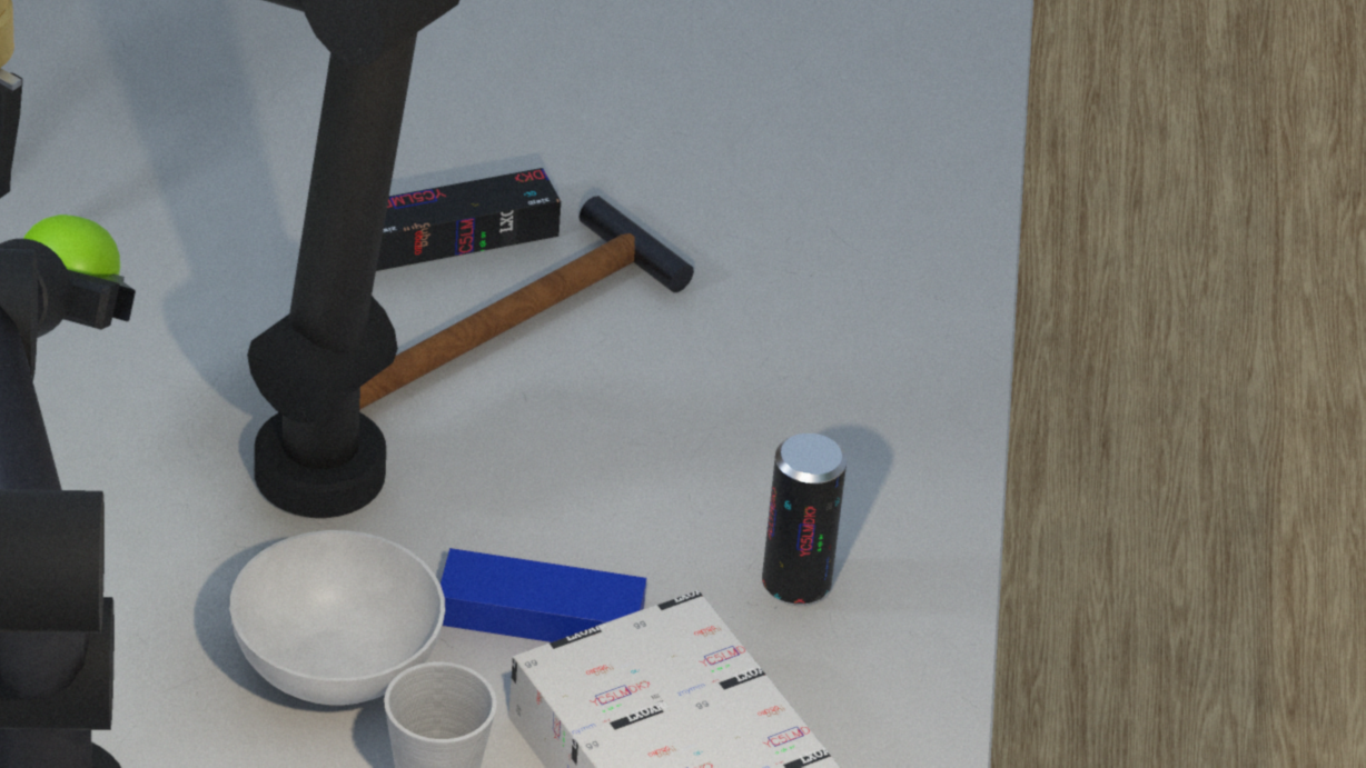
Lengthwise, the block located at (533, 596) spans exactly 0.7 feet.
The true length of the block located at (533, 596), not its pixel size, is 0.7 feet.
